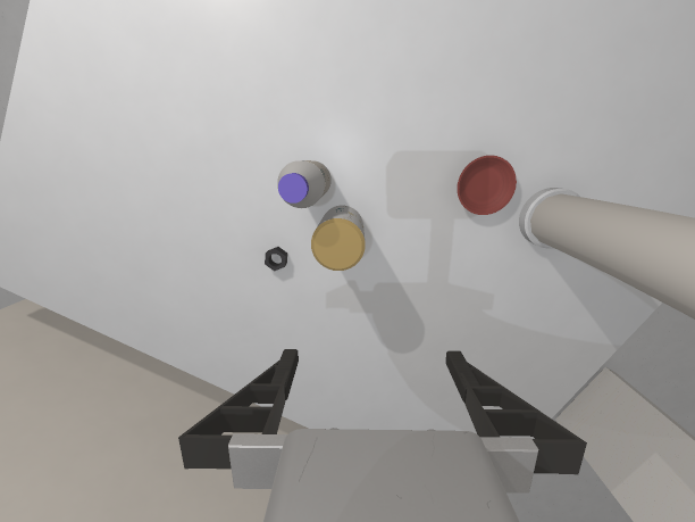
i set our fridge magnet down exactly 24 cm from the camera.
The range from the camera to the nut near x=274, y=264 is 51 cm.
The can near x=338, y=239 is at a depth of 38 cm.
